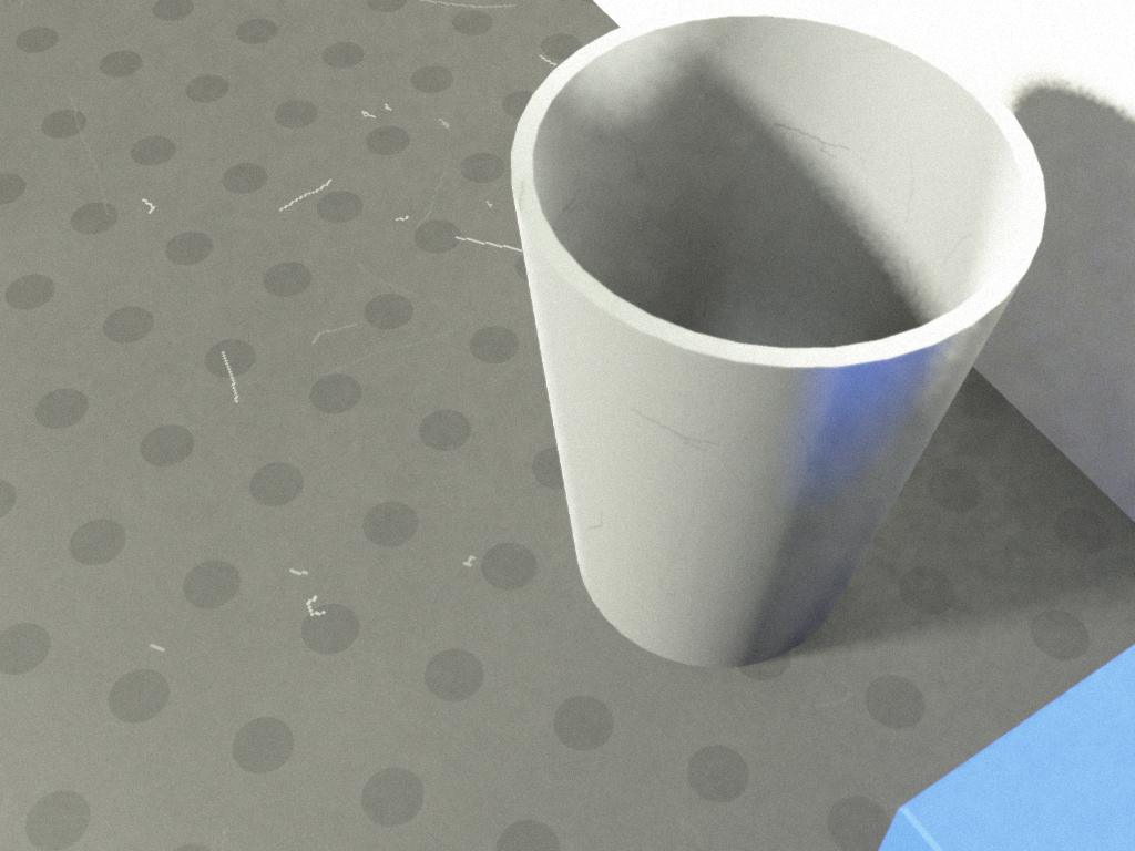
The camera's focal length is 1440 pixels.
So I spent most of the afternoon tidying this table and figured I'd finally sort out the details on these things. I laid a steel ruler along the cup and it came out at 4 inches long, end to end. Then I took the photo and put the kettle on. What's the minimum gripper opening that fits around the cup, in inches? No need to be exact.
3 inches
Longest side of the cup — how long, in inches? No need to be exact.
4 inches
